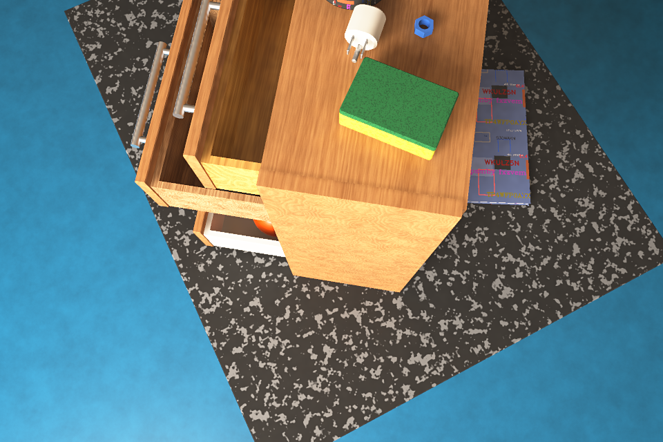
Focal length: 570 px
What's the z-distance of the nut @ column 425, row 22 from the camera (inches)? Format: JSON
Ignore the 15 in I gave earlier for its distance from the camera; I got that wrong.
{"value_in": 20.5}
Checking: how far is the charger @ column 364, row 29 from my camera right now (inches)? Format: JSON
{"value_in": 19.5}
